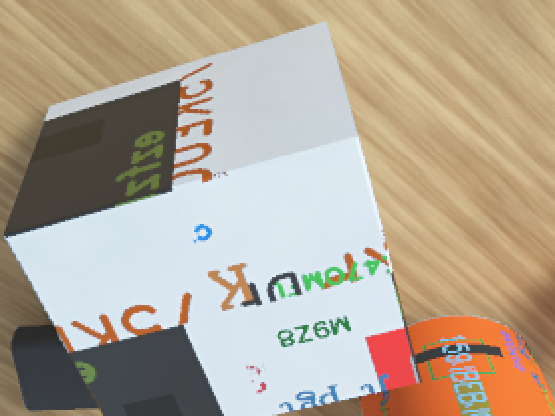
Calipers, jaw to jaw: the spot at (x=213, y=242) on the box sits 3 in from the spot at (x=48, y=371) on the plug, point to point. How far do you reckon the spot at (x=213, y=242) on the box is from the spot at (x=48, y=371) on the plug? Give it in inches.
3 in.

